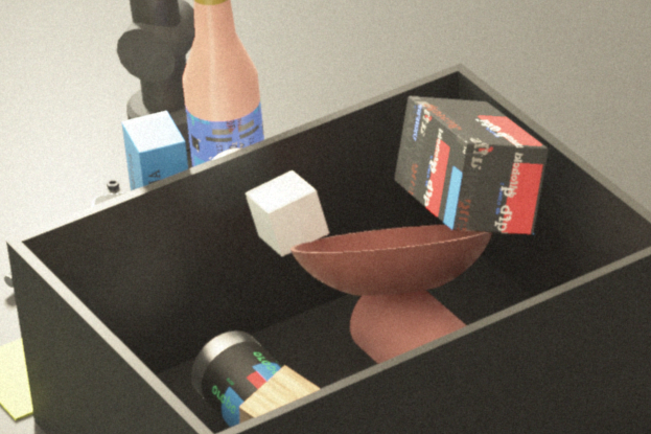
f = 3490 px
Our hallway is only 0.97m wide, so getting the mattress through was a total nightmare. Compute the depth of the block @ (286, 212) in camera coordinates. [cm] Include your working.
True span ~ 5.2 cm
Endpoints: (257, 228), (318, 198)
Span in the image = sqrt((318 - 257)**2 + (228 - 198)**2) = 68 px
Distance = focal length * true span / span in the image = 3490 * 5.2 / 68 = 266.9 cm
